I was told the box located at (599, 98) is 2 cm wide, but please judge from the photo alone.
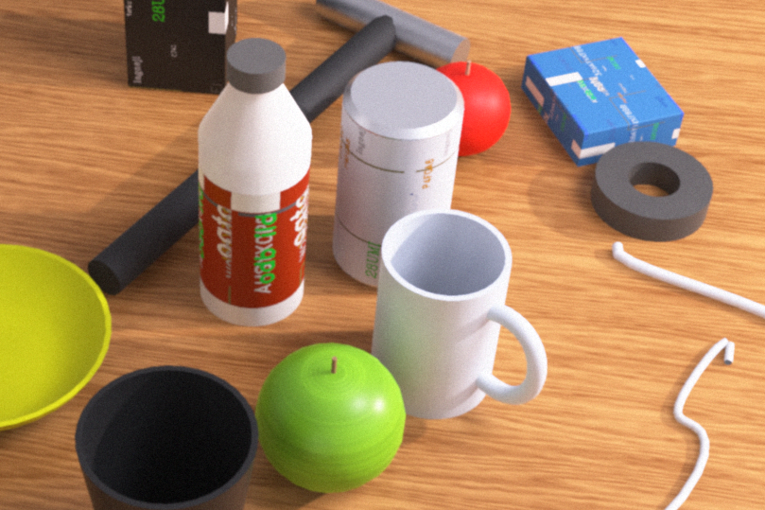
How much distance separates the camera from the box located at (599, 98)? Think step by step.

Actual size ≈ 7.9 cm
Edges: (540, 113), (661, 87)
Apparent size = √((661 − 540)² + (113 − 87)²) = 124 px
Focal length ≈ 1560 px
Depth = focal length × actual size ÷ apparent size = 1560 × 7.9 ÷ 124 = 99.4 cm
